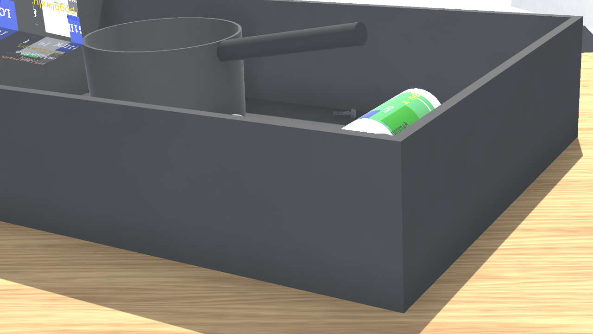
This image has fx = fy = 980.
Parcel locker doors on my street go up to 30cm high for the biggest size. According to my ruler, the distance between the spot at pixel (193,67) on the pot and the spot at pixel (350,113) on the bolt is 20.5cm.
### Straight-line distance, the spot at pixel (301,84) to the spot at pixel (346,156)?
It comes to 54.6cm.

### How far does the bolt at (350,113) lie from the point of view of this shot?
118.5cm from the camera.

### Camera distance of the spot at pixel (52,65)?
The depth is 130.6cm.

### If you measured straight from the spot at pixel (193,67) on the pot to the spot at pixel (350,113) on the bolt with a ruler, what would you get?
It's 20.5cm, as stated.

